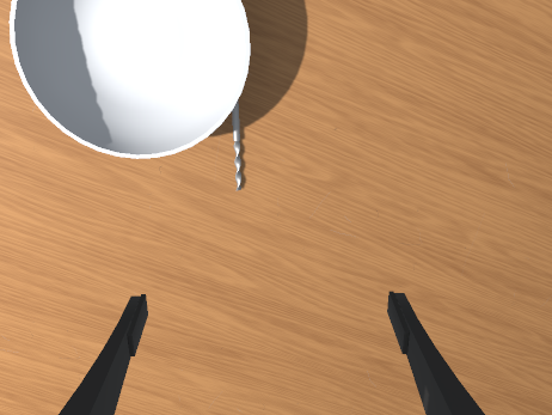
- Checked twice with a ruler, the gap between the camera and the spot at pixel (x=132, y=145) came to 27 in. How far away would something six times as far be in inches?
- 162 in
